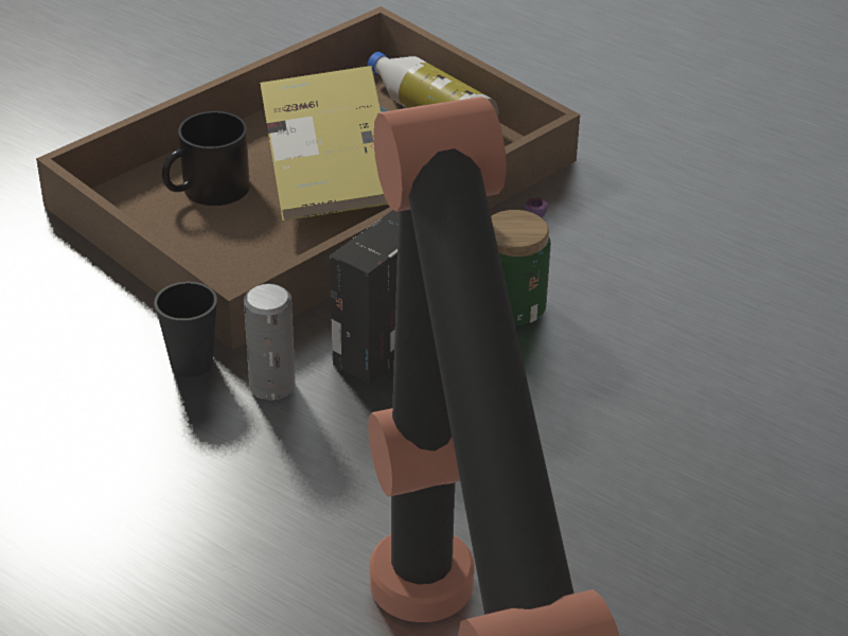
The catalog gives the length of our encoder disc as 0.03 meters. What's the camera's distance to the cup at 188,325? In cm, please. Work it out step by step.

Physical size: about 10.8 cm
Endpoints: (186, 282), (186, 375)
Apparent size = 375 - 282 = 93 px
Focal length: about 1730 px
Depth = focal length * physical size / apparent size = 1730 * 10.8 / 93 = 200.9 cm
